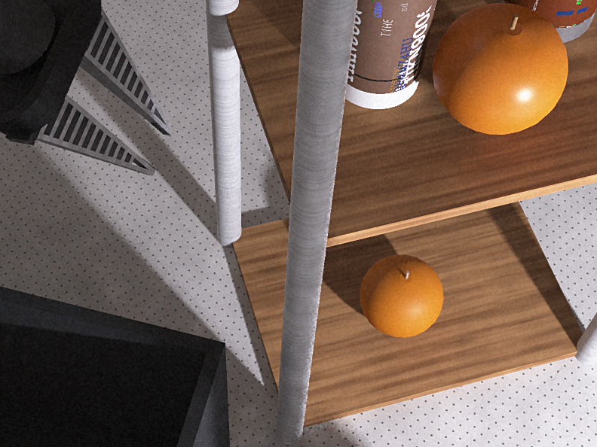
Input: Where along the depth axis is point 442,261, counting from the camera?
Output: 936 mm
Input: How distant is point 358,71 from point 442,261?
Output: 350 mm
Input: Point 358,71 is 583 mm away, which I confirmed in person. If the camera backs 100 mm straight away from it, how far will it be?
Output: 683 mm
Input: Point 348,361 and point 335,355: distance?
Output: 11 mm
